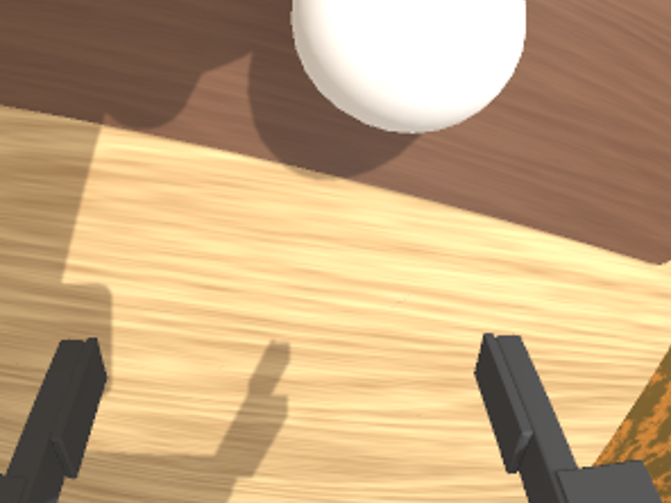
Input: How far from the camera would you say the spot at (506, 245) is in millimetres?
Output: About 249 mm
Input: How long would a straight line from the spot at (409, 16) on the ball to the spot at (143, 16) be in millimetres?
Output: About 102 mm
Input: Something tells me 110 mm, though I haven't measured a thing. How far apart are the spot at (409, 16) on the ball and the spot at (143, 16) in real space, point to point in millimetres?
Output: About 102 mm
